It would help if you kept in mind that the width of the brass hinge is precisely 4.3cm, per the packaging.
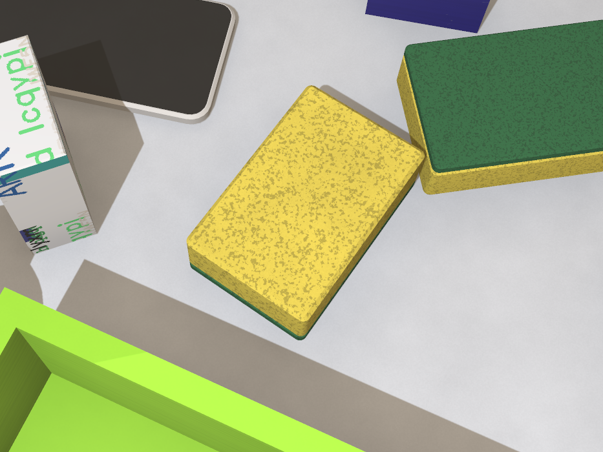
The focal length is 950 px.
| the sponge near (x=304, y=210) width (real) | 6.7cm |
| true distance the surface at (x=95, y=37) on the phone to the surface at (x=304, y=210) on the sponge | 15.2cm |
